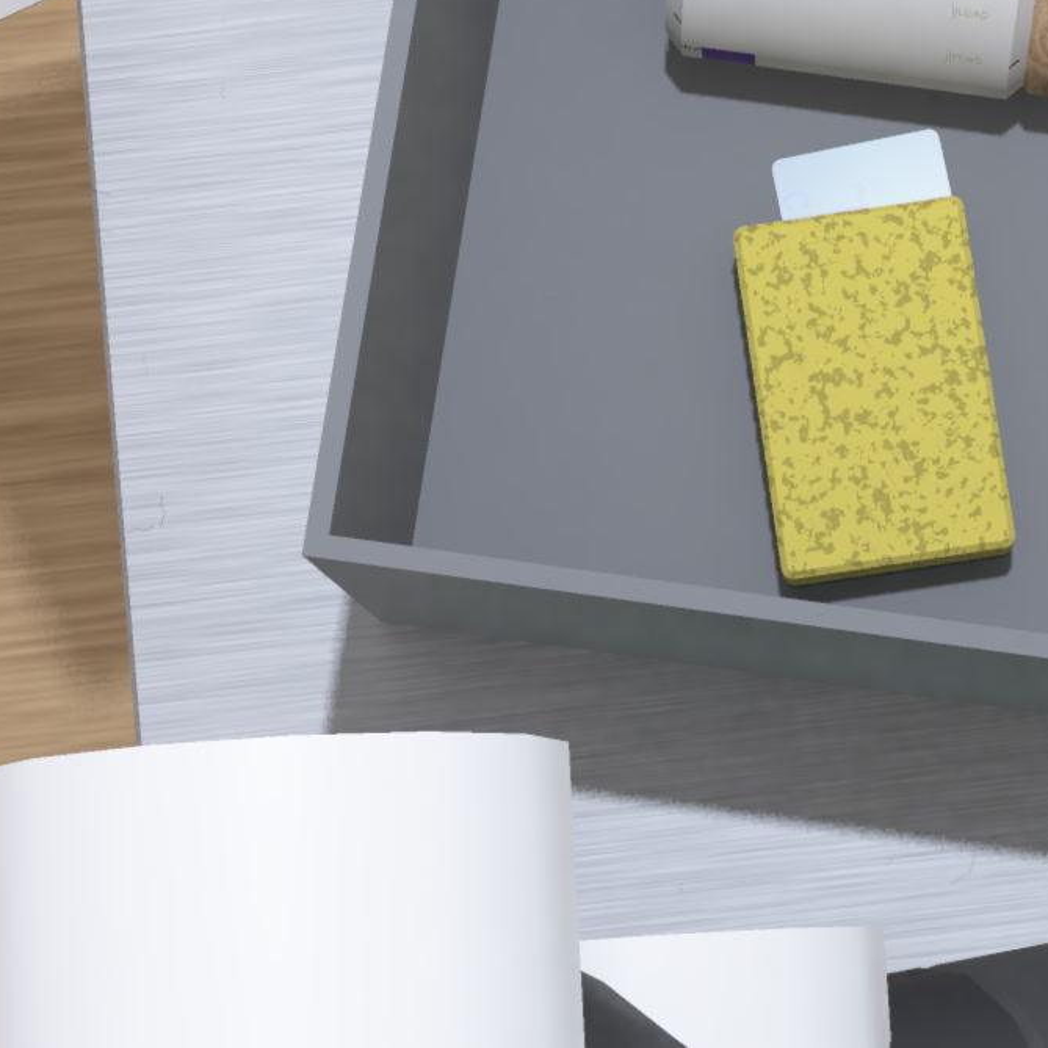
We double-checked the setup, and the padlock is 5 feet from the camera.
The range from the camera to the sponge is 4 feet.
